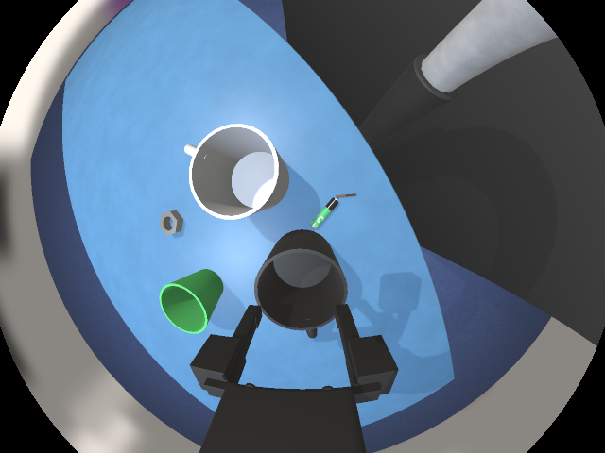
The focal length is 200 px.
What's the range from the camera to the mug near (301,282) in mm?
approx. 260 millimeters

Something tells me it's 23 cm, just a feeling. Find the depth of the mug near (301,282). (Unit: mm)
approx. 260 millimeters

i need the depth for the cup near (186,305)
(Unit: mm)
approx. 230 millimeters

